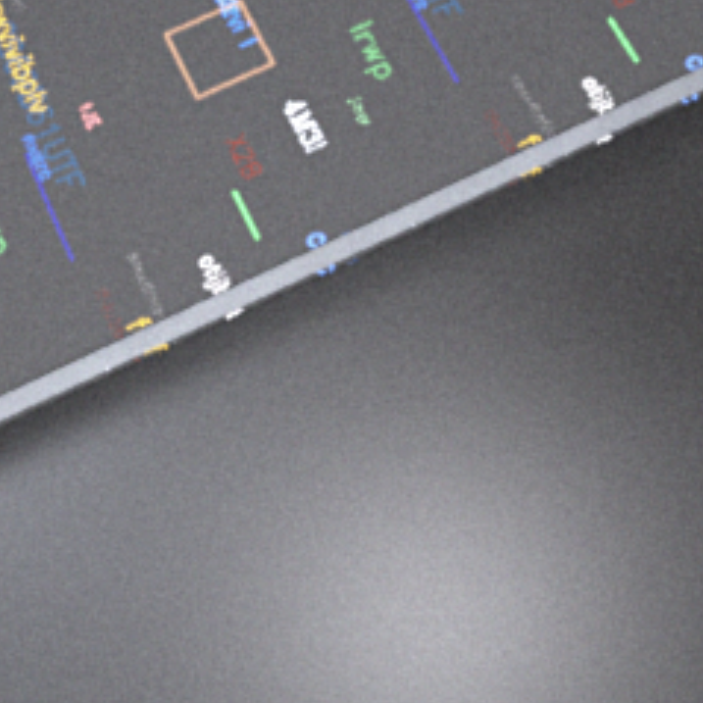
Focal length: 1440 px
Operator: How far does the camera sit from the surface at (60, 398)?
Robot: Estimated at 0.353 m.
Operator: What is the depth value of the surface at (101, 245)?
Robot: Close to 0.349 m.
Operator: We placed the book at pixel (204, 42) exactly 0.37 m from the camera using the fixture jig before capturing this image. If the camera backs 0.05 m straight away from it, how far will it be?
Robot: That comes to 0.42 m.
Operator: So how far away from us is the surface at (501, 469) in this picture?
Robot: The depth is 0.338 m.
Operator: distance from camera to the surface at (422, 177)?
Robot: Depth: 0.349 m.
